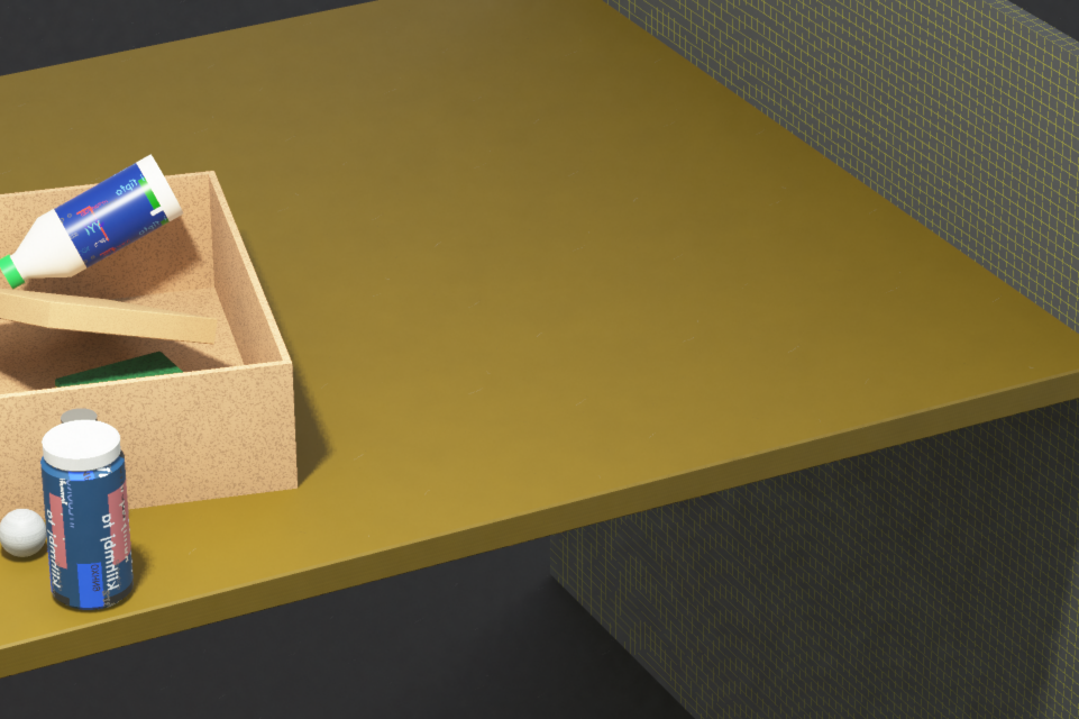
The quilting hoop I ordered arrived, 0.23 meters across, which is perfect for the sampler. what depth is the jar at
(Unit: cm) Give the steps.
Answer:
Actual size ≈ 6.5 cm
Endpoints: (45, 518), (126, 511)
Size in pixels = sqrt((126 - 45)^2 + (518 - 511)^2) = 81 px
Focal length ≈ 3590 px
Depth = focal length * actual size / size in pixels = 3590 * 6.5 / 81 = 288.1 cm
